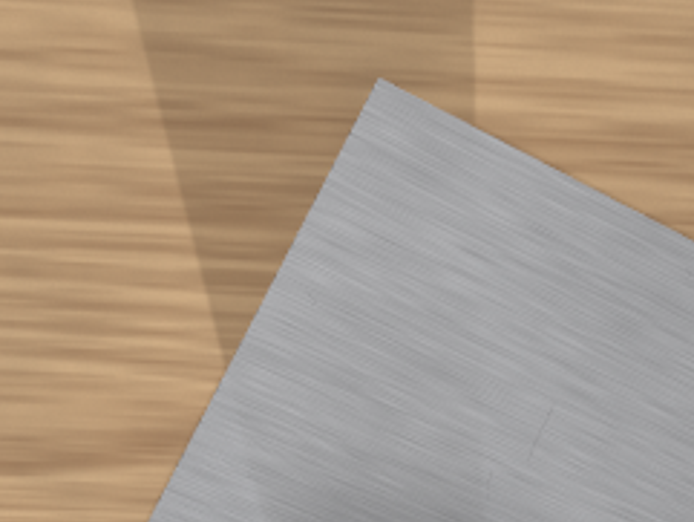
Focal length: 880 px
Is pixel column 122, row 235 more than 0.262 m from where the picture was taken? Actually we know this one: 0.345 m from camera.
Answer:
yes
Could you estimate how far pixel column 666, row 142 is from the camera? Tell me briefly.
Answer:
The camera is 0.377 m from pixel column 666, row 142.
